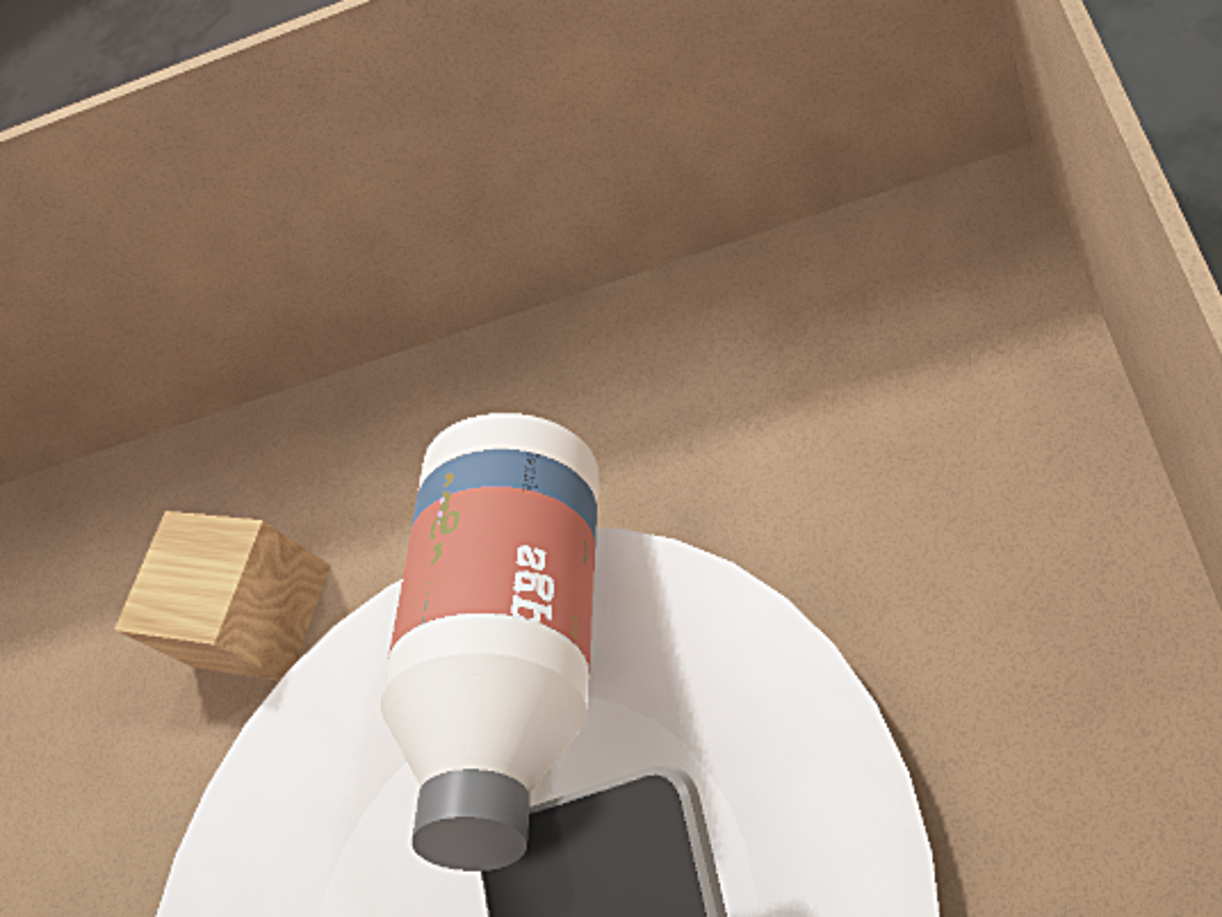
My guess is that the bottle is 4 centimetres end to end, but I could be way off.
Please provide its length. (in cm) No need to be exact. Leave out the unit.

13

